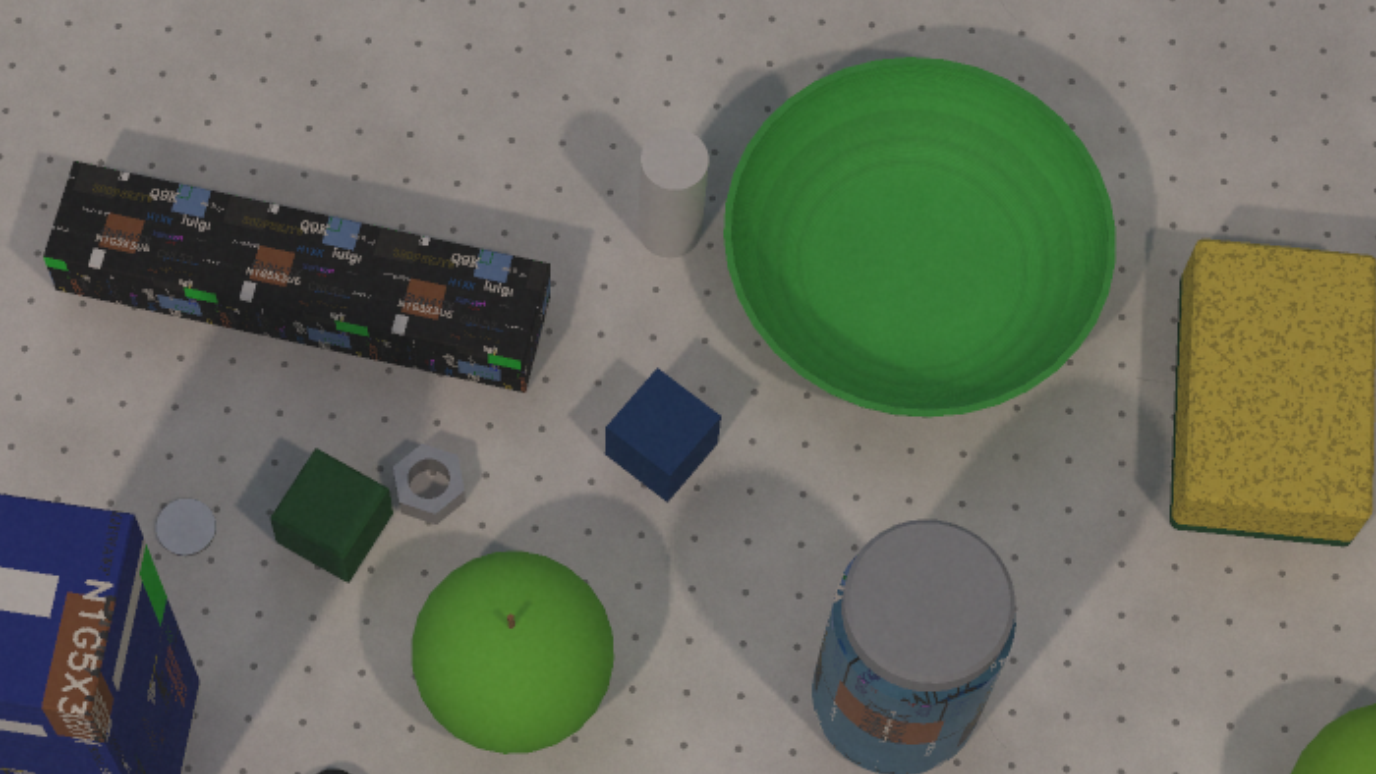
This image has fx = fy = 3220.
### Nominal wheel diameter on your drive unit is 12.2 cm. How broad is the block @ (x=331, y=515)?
3.8 cm

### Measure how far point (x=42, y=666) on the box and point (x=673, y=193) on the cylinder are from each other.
34.1 cm

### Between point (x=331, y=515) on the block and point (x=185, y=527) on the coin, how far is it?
6.7 cm

